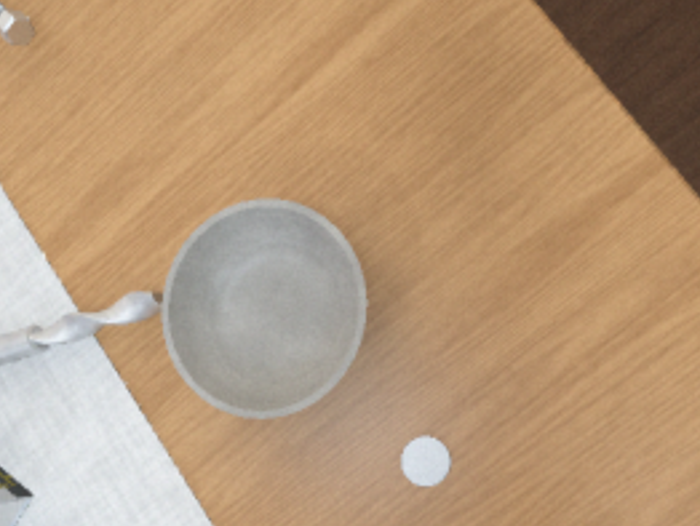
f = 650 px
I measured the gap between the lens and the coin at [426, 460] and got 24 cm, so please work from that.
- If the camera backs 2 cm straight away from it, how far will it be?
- 26 cm
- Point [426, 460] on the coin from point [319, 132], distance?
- around 14.1 cm
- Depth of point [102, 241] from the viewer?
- around 31.2 cm
